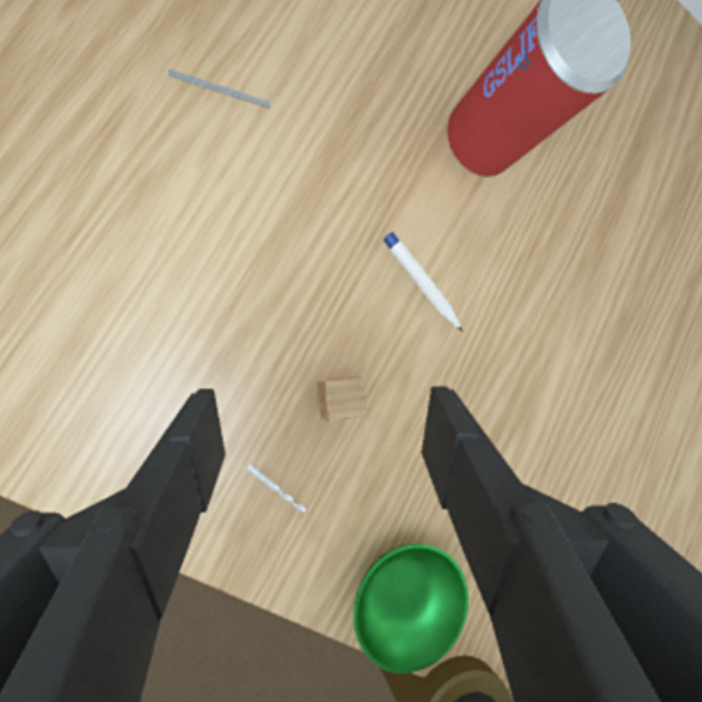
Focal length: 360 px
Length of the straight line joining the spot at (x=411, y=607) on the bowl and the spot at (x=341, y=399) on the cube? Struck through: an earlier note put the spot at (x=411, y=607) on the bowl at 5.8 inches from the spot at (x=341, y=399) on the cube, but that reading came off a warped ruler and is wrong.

about 7.6 inches

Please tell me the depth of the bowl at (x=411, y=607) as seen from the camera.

about 11.9 inches

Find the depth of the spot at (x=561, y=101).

about 10.5 inches

